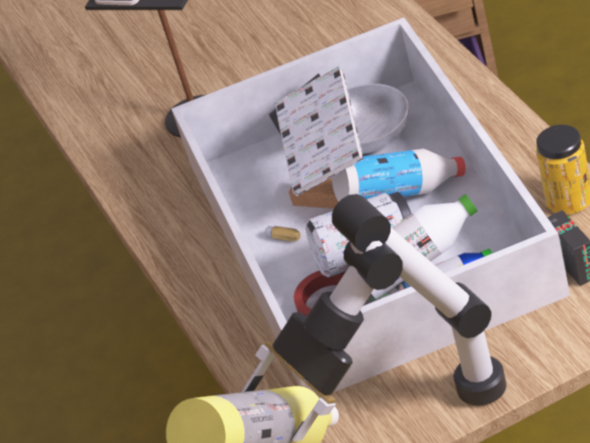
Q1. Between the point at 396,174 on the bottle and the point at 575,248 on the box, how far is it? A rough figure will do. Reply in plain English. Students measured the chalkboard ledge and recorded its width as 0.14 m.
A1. A string stretched from the point at 575,248 on the box to the point at 396,174 on the bottle would measure 0.3 m.

